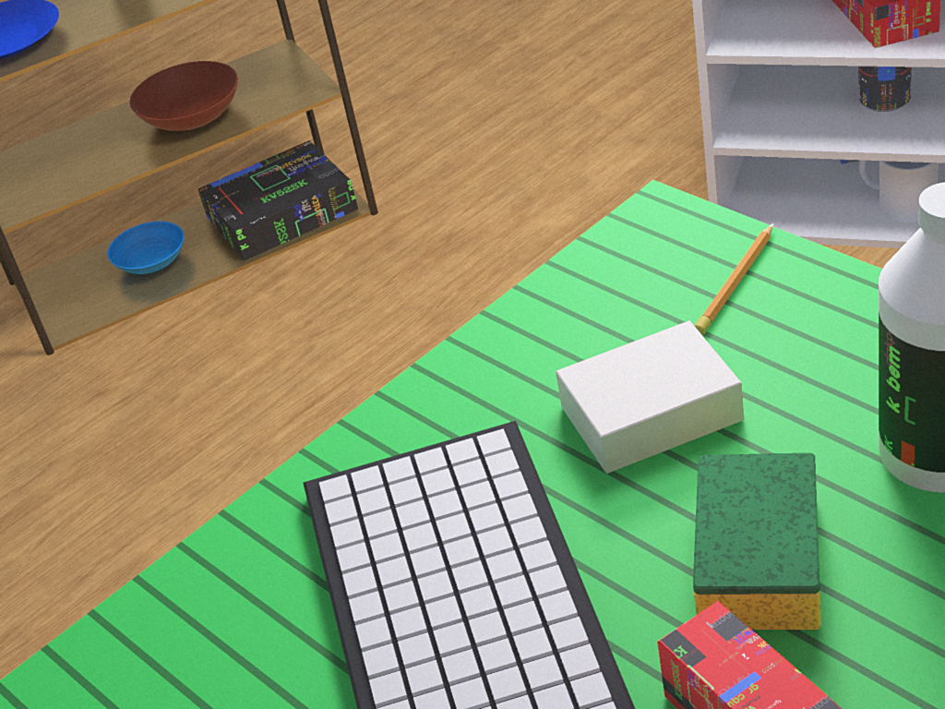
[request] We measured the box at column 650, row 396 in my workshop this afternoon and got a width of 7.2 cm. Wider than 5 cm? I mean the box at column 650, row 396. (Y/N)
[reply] Y
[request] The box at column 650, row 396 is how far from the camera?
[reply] 70.7 cm.
